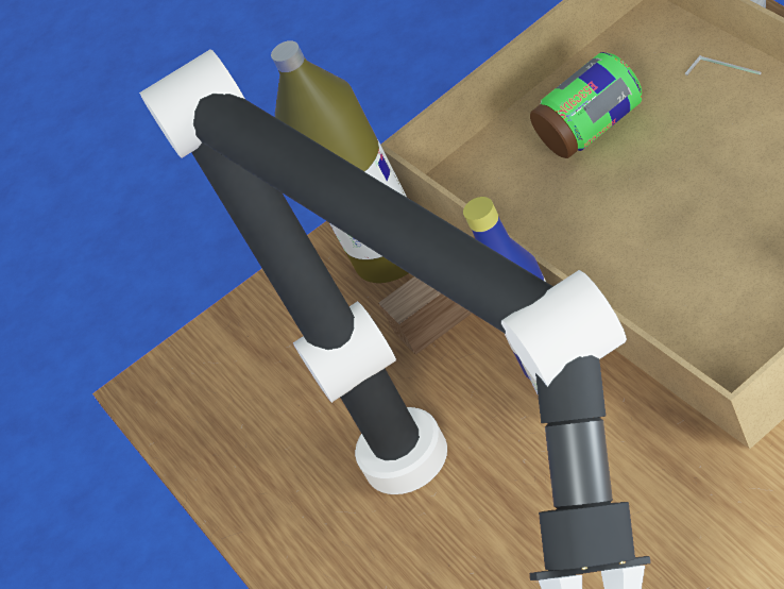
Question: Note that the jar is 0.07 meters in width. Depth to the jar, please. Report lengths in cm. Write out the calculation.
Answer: Physical size ≈ 7.0 cm, as given
Edges: (566, 80), (606, 129)
Size in the image = √((606 − 566)² + (129 − 80)²) = 63 px
Focal length ≈ 2100 px
Depth = focal length × physical size / size in the image = 2100 × 7.0 / 63 = 233.3 cm
